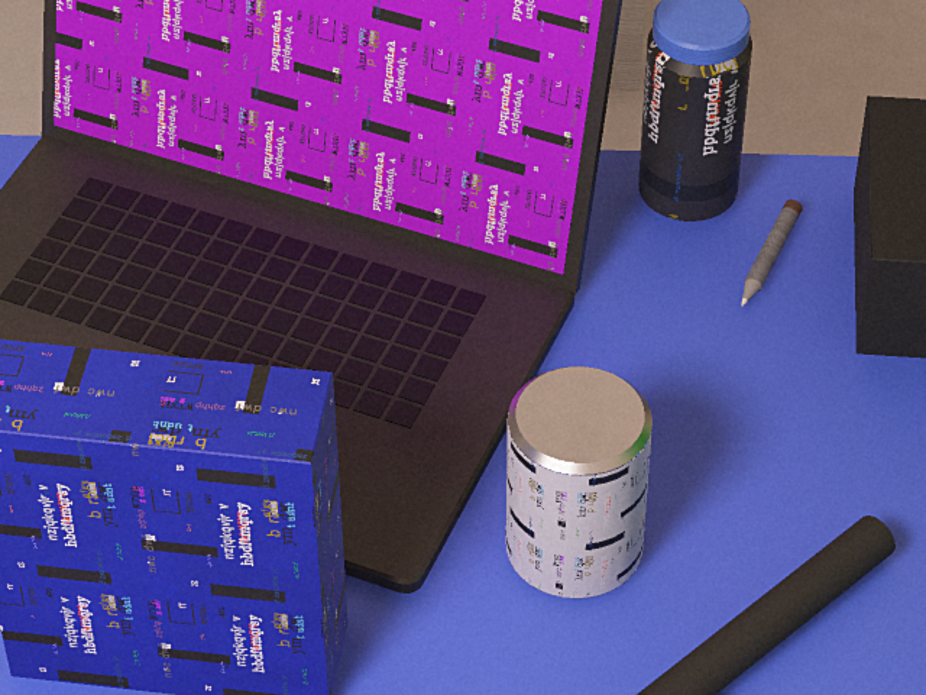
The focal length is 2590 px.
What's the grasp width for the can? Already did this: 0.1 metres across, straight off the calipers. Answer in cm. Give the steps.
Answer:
Actual span ≈ 10.0 cm (given)
No estimate is needed, so the answer is 10.0 cm.
